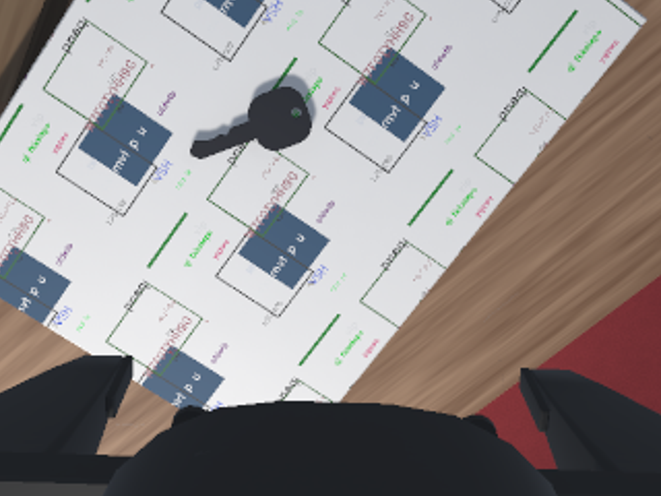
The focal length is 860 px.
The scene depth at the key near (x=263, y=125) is 33.2 cm.
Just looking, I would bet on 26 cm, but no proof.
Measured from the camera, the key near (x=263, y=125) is 33.2 cm away.
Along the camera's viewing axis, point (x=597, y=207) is 42.1 cm out.
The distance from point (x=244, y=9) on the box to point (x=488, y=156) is 11.2 cm.
